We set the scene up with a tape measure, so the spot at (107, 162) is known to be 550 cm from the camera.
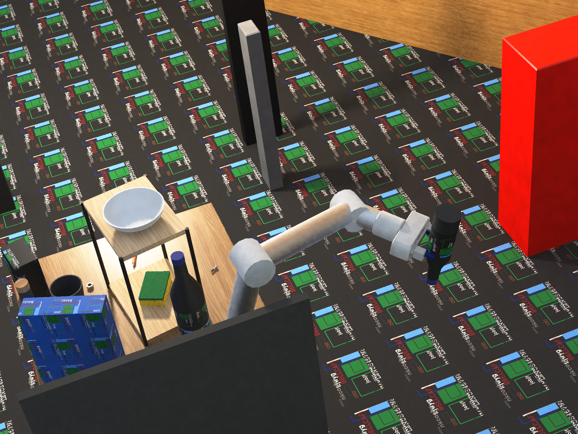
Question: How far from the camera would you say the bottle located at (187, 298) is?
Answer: 290 cm.

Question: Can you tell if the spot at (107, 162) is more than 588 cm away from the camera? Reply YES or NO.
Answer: NO.

